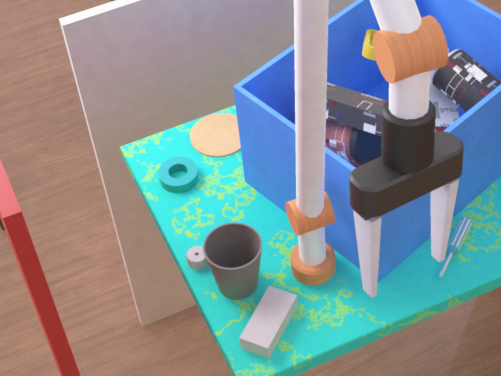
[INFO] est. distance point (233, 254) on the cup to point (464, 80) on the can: 0.5 m
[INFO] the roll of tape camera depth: 1.9 m
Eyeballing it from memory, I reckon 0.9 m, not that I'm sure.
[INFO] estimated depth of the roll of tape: 1.9 m
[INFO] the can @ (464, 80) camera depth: 1.8 m
